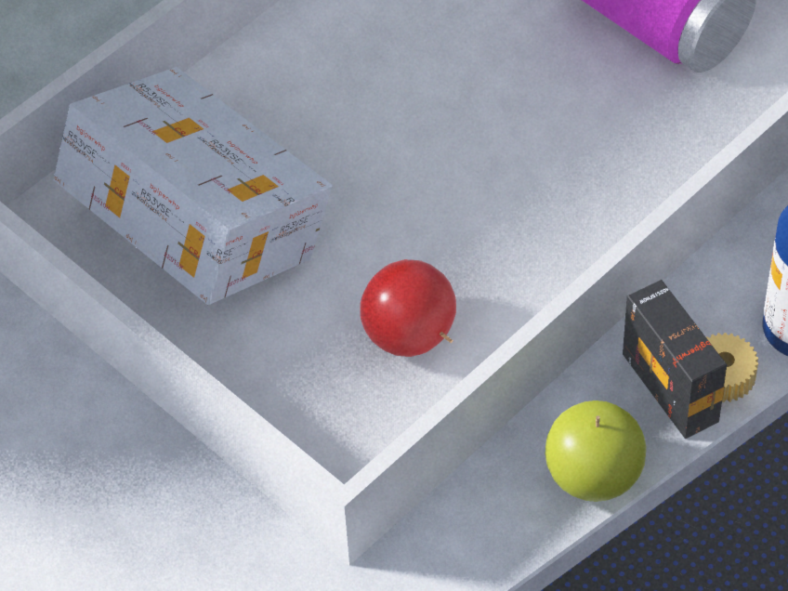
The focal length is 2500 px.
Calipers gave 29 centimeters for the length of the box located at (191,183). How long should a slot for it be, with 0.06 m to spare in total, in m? 0.35 m
